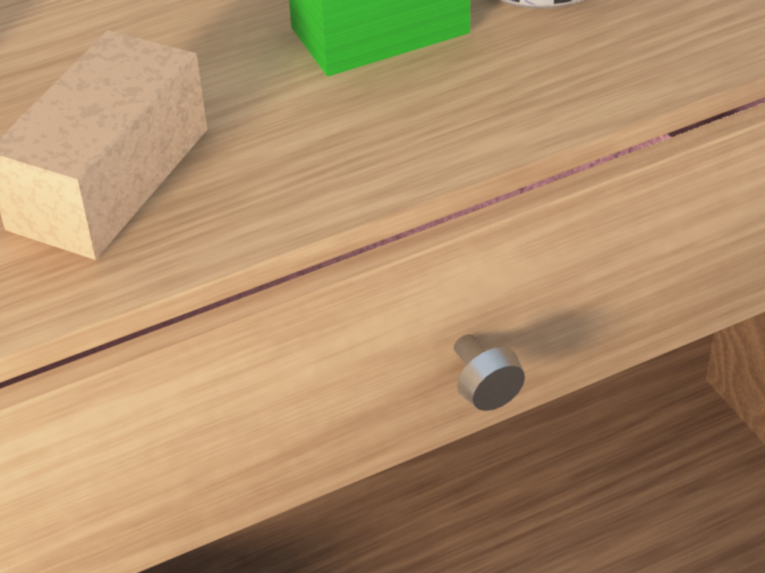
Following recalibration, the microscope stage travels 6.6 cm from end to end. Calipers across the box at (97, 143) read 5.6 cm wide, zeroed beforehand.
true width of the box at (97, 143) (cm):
5.6
